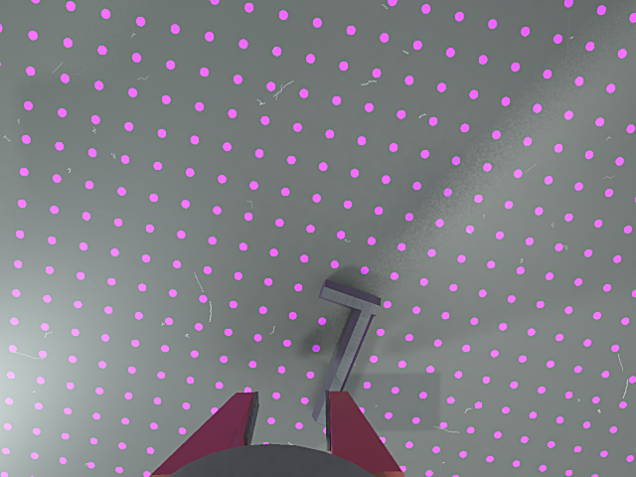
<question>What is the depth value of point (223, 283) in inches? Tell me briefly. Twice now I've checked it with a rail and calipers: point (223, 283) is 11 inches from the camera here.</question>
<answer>11 inches from the camera.</answer>
